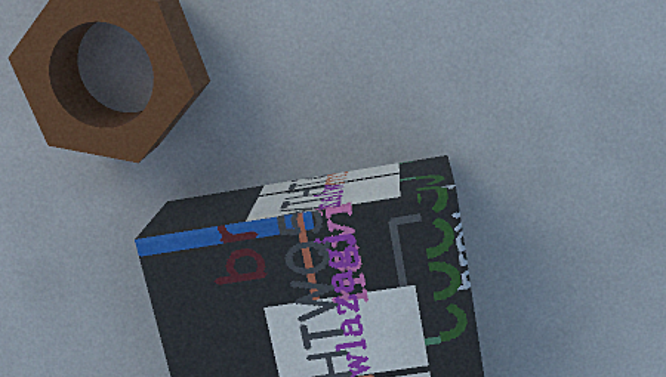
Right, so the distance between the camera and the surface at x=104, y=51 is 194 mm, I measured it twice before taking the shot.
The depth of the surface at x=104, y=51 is 194 mm.
